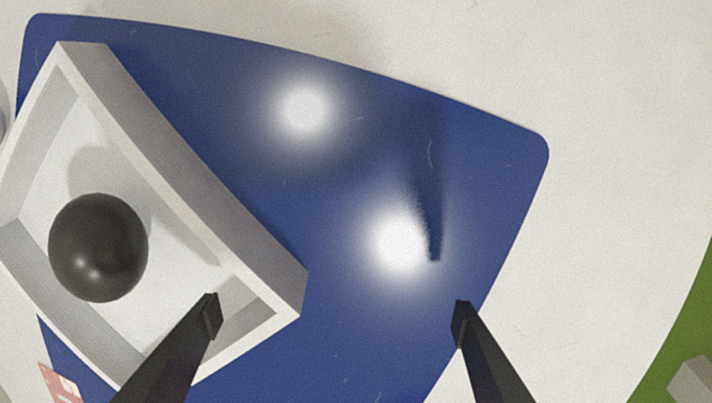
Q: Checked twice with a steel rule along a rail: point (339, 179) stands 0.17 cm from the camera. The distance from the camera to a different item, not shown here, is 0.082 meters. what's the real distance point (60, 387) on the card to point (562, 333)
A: About 0.458 meters
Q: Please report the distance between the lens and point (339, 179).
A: Roughly 0.17 meters. The 0.17 cm figure must have the wrong number or unit.
